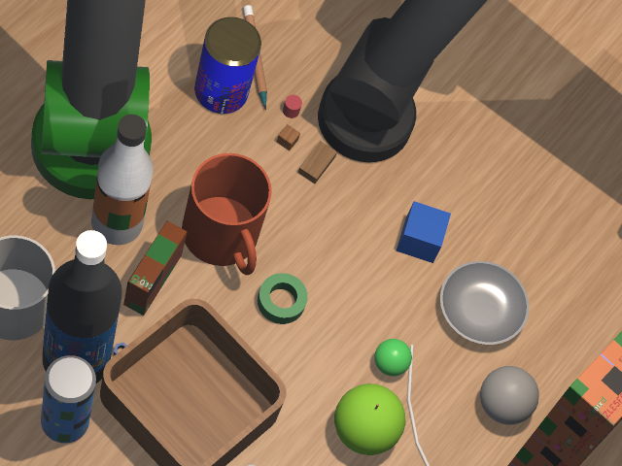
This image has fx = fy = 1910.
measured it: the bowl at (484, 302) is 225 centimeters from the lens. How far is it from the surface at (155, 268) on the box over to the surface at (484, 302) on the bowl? 40 centimeters.
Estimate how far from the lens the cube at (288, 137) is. 229 centimeters.
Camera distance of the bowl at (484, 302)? 225 centimeters.
